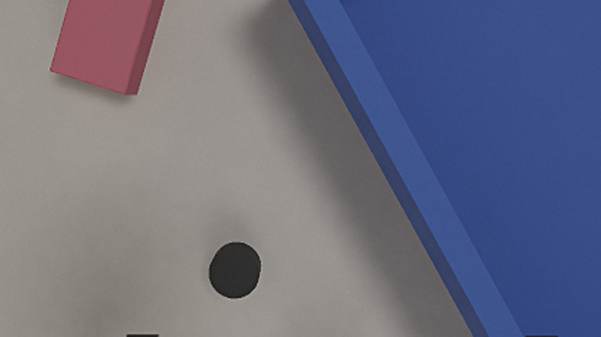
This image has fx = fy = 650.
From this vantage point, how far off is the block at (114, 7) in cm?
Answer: 22
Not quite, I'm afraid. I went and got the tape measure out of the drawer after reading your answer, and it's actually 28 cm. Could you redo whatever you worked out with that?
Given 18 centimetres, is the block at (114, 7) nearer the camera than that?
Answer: Nope.
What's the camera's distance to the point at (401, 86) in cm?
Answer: 30.4
